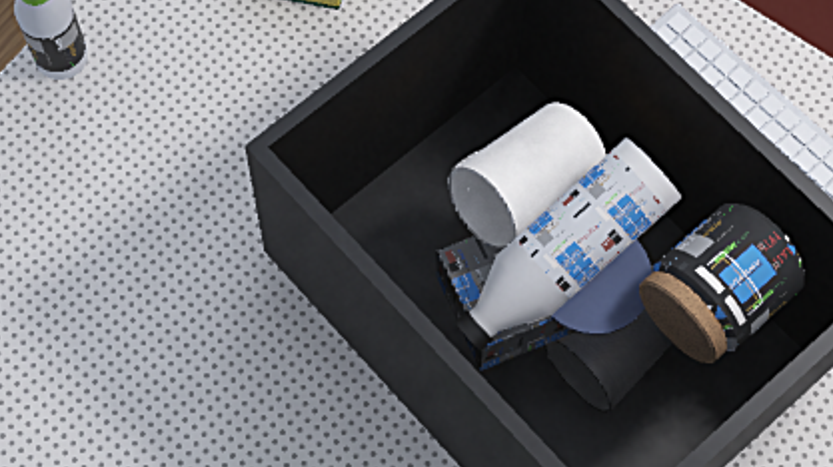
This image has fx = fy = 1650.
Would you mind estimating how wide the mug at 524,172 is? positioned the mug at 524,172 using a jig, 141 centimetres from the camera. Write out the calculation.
Distance = 141.0 cm (your figure)
Endpoints: (496, 140), (552, 202)
Span in the image = √((552 - 496)² + (202 - 140)²) = 84 px
Actual span = distance × span in the image / focal length = 141.0 × 84 / 1650 = 7.2 cm
